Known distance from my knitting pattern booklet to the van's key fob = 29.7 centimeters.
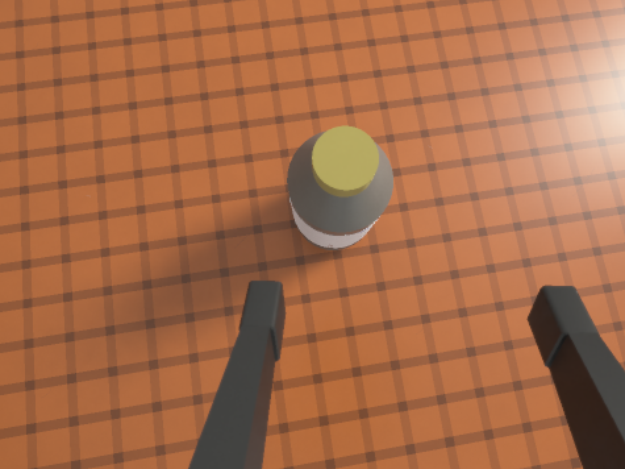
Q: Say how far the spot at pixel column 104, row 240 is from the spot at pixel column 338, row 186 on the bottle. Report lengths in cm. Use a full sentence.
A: The segment joining the spot at pixel column 338, row 186 on the bottle and the spot at pixel column 104, row 240 has a length of 19.6 centimeters.
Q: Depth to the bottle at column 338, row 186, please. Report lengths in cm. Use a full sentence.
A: The depth of the bottle at column 338, row 186 is 19.3 centimeters.
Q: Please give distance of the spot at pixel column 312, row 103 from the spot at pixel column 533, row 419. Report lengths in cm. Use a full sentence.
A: In the real scene, the spot at pixel column 312, row 103 and the spot at pixel column 533, row 419 are separated by 26.6 centimeters, point to point.
